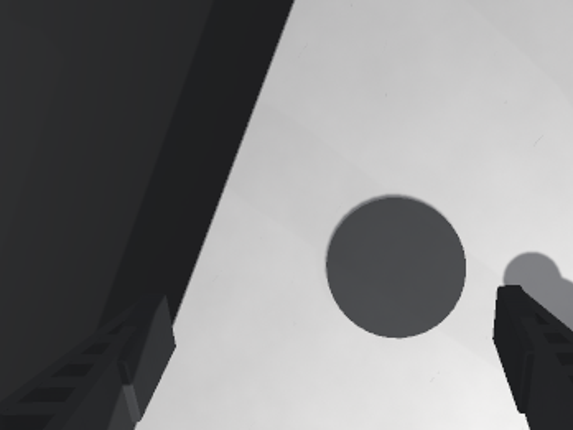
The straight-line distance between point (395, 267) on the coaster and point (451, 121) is 108 mm.
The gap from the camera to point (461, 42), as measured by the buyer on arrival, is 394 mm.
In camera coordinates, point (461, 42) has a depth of 394 mm.
